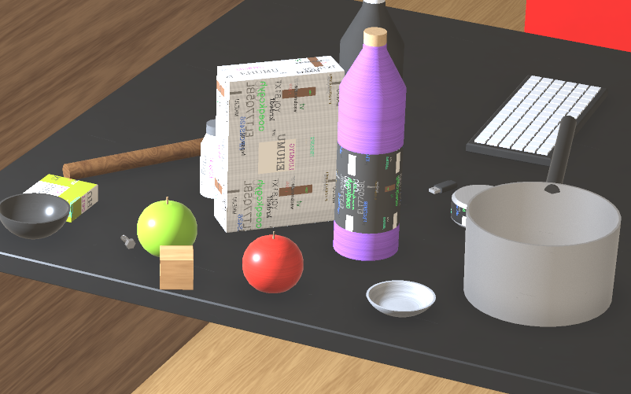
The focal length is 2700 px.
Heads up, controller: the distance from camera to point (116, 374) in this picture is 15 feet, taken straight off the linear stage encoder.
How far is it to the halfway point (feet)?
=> 7.5 feet.
